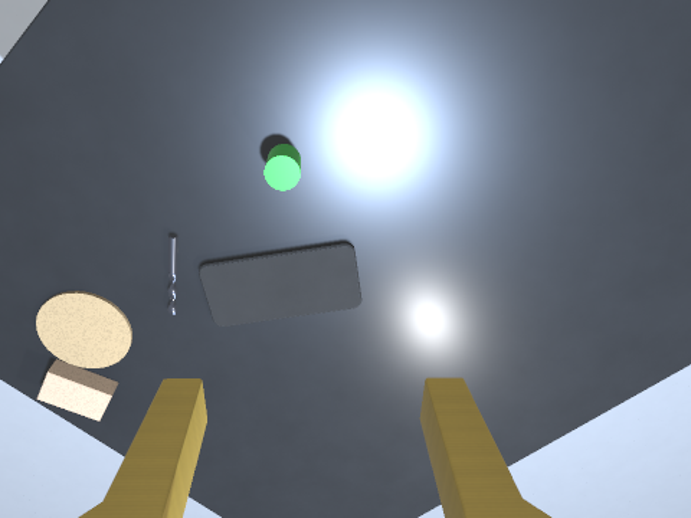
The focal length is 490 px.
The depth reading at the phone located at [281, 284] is 18 inches.
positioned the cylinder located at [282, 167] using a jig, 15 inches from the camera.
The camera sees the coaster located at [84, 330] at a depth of 19 inches.
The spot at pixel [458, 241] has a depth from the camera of 18 inches.
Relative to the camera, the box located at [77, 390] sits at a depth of 19 inches.
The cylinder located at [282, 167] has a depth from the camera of 15 inches.
